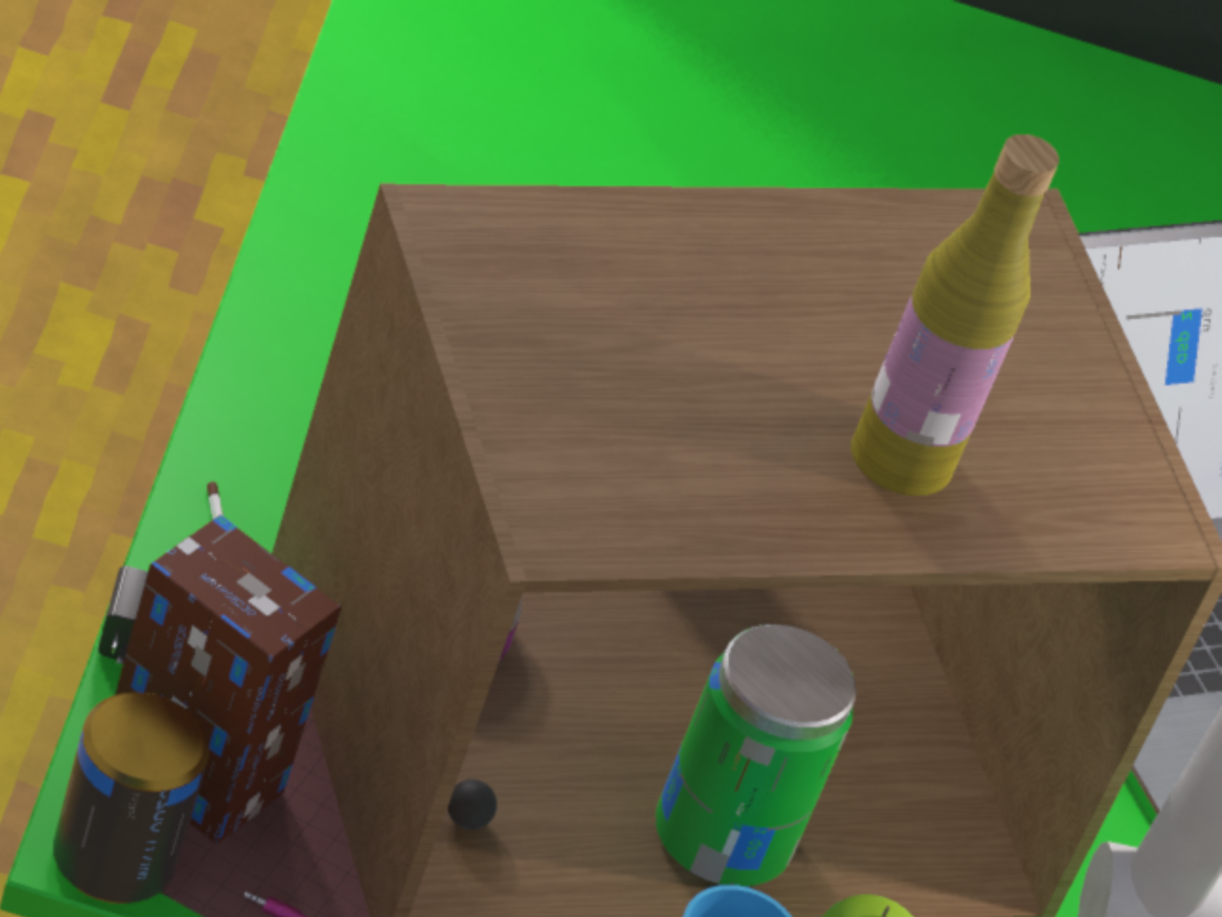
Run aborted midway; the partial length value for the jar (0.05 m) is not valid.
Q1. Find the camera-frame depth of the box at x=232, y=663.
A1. The box at x=232, y=663 sits about 2.63 m away.

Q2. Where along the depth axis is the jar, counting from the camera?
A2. That's 2.68 m.

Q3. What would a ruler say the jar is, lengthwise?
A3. Maybe 0.16 m.

